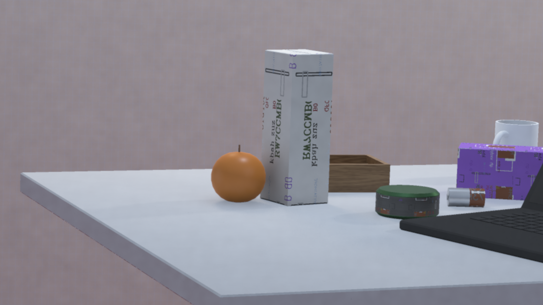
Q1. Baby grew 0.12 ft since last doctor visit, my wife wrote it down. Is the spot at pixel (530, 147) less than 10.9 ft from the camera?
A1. Yes.

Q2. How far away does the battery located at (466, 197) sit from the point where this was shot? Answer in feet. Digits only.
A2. 8.7

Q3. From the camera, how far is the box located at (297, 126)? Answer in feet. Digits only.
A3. 8.5

